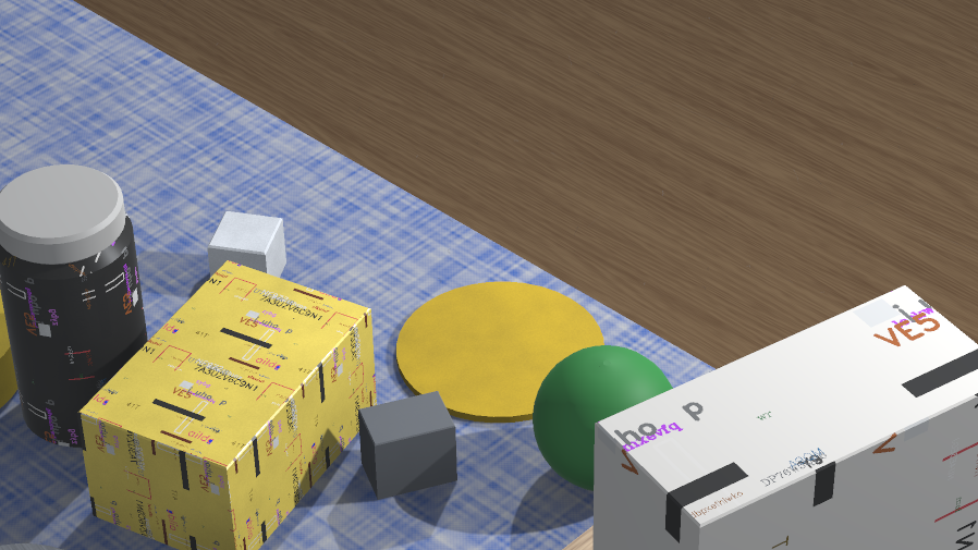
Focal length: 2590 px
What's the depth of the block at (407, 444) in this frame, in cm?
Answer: 117.3 cm
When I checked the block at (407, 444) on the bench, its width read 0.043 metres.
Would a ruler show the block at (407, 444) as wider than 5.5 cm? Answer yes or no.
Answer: no
